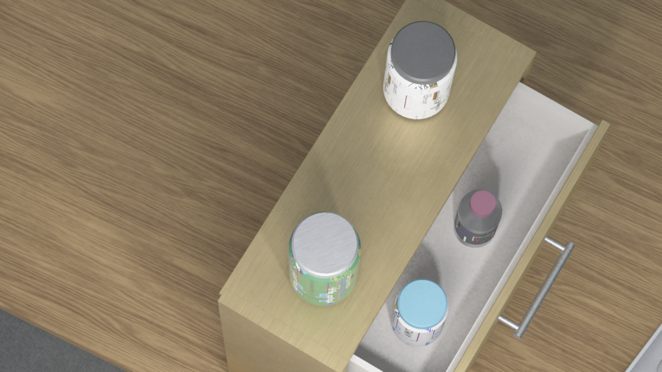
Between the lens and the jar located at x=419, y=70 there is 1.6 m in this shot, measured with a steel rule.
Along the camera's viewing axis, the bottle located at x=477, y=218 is 1.7 m out.
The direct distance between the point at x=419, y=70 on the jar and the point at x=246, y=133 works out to 0.5 m.
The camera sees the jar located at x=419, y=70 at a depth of 1.6 m.
